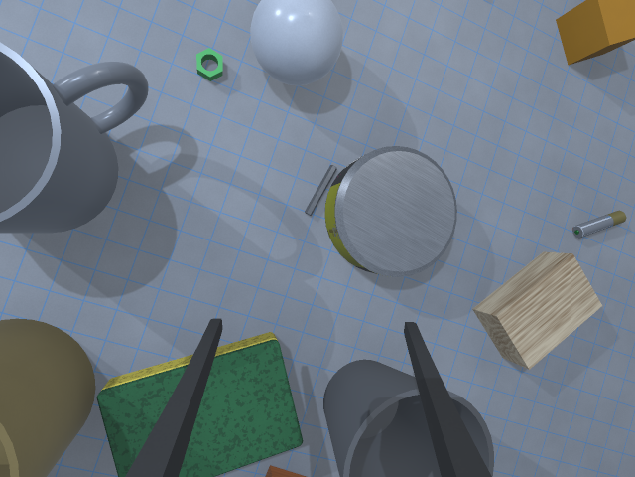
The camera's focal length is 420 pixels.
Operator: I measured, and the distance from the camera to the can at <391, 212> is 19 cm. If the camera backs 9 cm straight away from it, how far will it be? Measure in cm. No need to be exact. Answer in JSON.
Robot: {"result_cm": 28}
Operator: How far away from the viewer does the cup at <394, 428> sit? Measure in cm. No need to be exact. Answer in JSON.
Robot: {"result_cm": 21}
